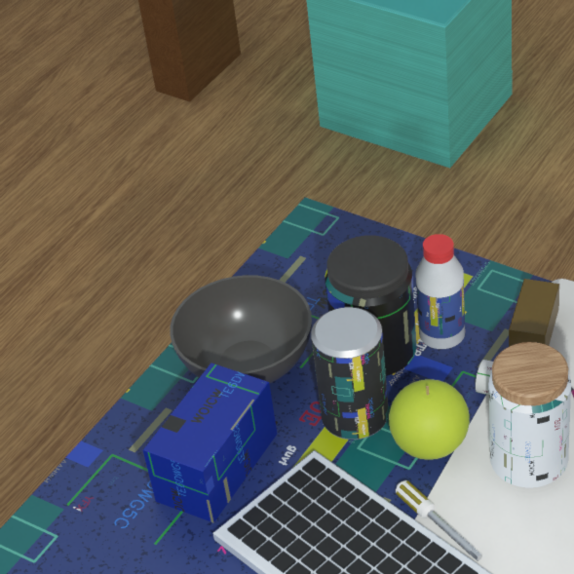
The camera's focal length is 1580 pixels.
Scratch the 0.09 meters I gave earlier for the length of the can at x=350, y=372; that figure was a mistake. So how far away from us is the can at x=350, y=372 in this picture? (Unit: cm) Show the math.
Real span ≈ 13.2 cm
Edge pixels: (344, 307), (357, 438)
Span in pixels = √((357 − 344)² + (438 − 307)²) = 132 px
Depth = focal length × real span / span in pixels = 1580 × 13.2 / 132 = 158.0 cm
